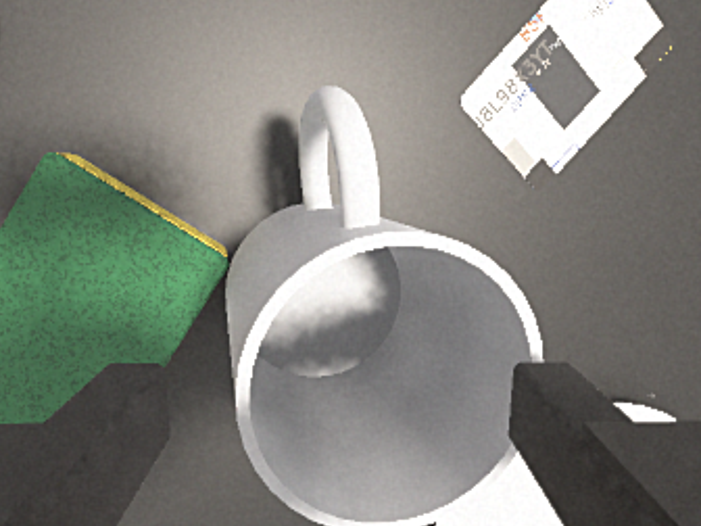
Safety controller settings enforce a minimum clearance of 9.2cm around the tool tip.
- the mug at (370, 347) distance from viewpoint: 25.4cm
